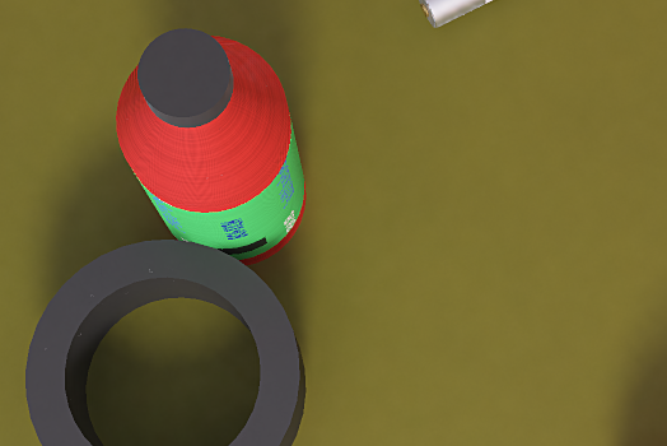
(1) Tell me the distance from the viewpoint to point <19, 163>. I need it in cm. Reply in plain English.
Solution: Point <19, 163> has a depth from the camera of 74.7 centimeters.
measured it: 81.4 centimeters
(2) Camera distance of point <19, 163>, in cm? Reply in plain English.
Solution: Along the camera's viewing axis, point <19, 163> is 81.4 centimeters out.
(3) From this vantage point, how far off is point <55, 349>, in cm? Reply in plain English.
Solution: Along the camera's viewing axis, point <55, 349> is 74.2 centimeters out.
